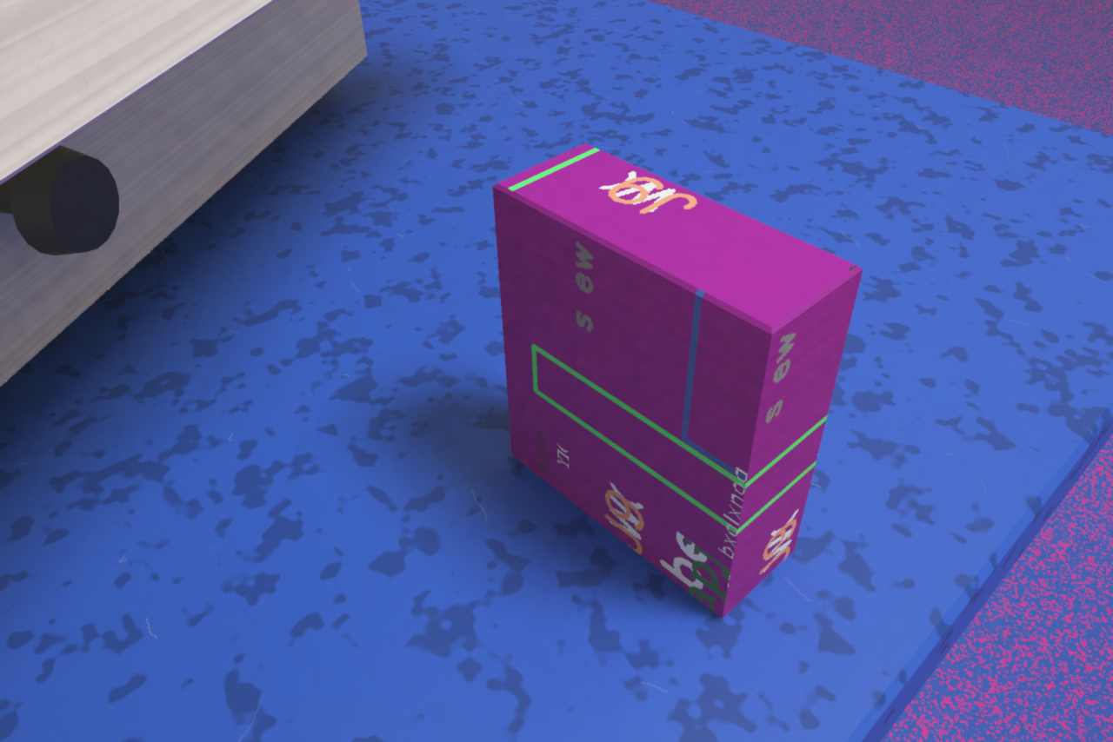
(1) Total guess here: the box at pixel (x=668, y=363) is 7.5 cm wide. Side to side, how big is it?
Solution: 7.6 cm
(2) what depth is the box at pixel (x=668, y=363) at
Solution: 16.9 cm
